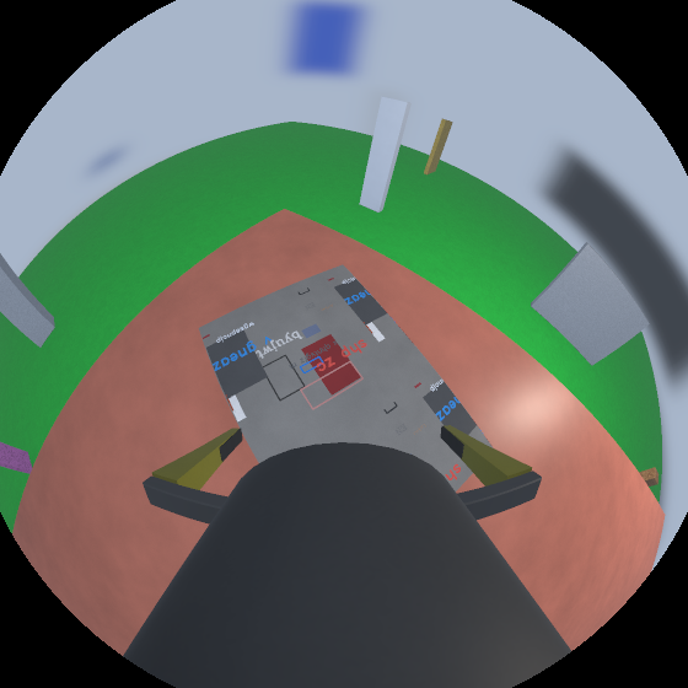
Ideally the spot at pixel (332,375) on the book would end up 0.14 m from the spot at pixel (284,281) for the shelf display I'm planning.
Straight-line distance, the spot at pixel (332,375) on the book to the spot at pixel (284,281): 0.12 m.
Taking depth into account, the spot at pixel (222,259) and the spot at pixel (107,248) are 2.15 m apart.
